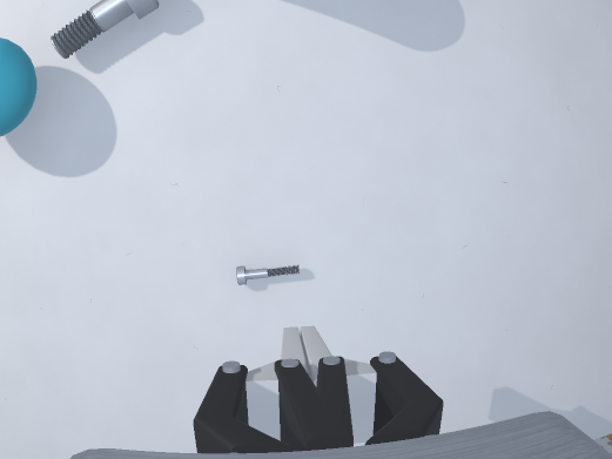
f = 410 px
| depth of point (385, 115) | 25 cm |
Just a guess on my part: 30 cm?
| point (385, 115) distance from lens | 25 cm |
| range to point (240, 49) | 24 cm |
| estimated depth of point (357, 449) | 6 cm |
